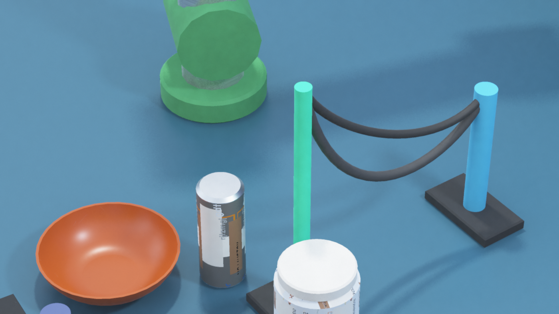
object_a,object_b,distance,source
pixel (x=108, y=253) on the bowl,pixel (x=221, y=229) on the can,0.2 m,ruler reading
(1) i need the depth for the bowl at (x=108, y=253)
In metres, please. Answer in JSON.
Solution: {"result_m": 2.07}
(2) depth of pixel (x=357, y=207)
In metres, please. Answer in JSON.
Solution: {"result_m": 2.15}
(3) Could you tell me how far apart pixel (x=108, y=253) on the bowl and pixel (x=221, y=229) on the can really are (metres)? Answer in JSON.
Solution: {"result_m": 0.2}
